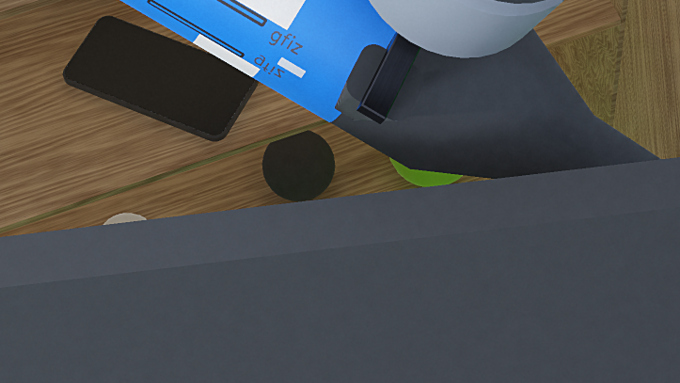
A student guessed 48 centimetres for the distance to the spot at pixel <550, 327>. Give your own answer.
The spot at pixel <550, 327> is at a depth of 72 centimetres.
